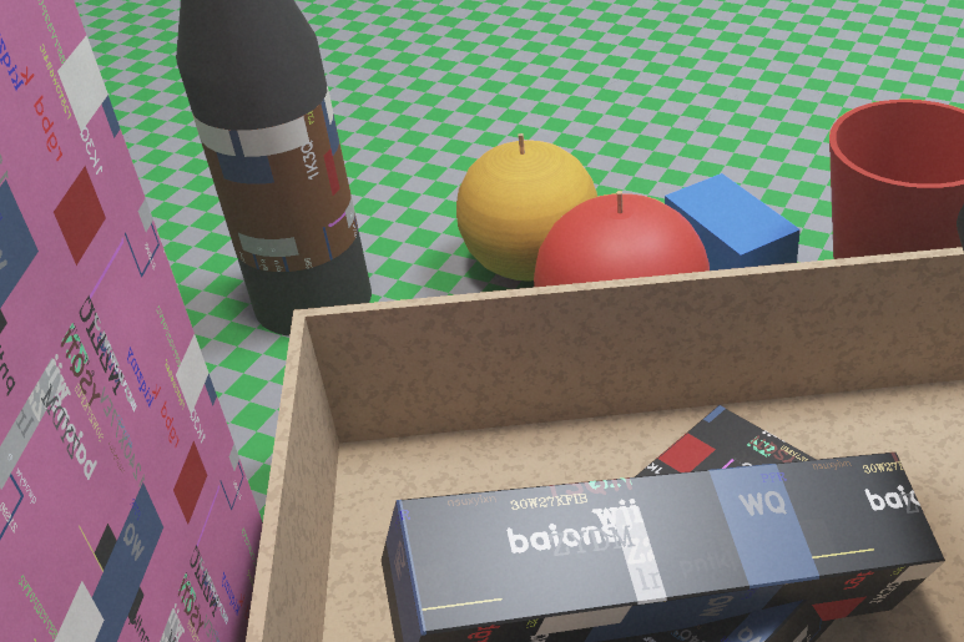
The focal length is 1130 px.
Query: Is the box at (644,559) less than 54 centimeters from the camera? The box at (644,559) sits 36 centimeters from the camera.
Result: Yes
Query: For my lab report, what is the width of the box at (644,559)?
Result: Roughly 5.1 centimeters
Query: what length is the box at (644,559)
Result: Roughly 18.7 centimeters
